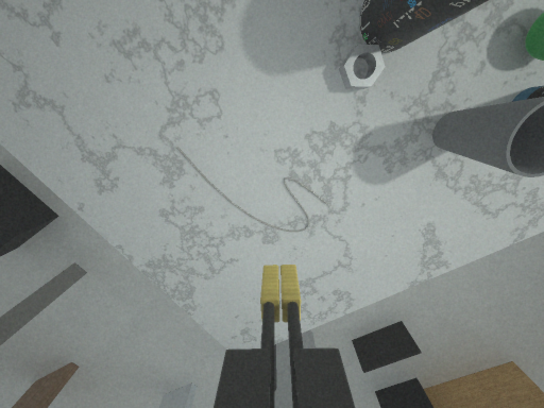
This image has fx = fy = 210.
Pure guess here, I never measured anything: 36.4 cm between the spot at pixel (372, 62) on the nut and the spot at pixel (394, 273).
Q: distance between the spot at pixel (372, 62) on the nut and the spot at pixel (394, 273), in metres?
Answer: 0.321
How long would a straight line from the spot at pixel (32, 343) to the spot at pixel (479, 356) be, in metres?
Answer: 3.867
